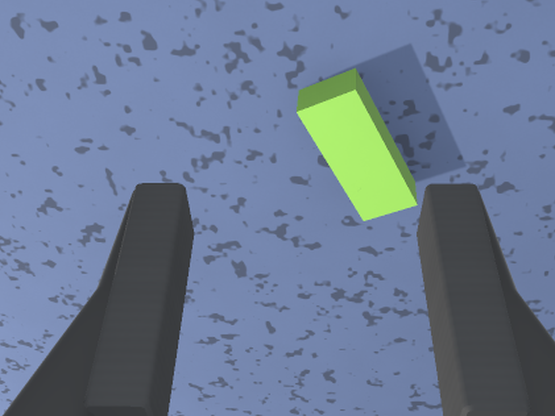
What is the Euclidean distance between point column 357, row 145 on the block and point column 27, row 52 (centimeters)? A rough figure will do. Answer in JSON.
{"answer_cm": 11}
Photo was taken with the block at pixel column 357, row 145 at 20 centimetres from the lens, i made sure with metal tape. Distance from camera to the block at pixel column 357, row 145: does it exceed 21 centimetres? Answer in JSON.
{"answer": false}
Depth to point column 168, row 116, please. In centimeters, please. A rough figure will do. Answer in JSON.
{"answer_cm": 21}
